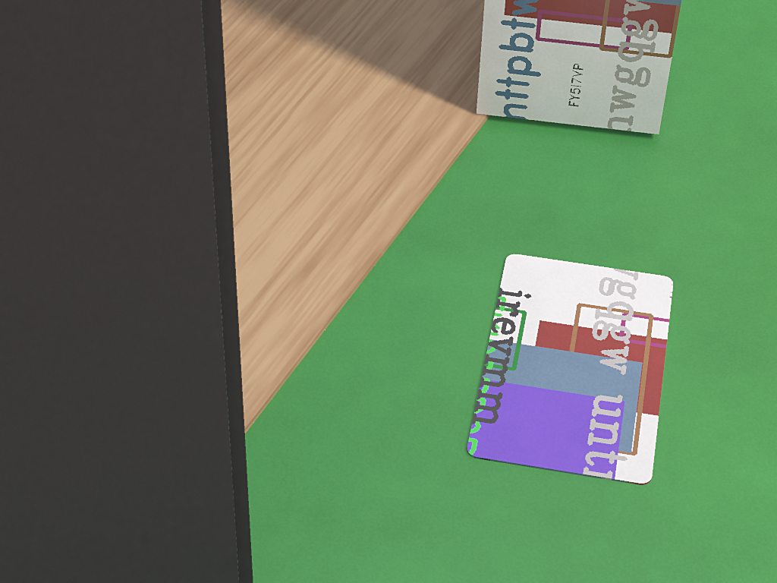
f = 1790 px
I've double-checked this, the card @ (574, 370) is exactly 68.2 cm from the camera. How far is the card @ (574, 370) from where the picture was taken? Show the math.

Distance from the camera = 68.2 cm (your figure)
There's nothing to calculate: the depth is 68.2 cm.
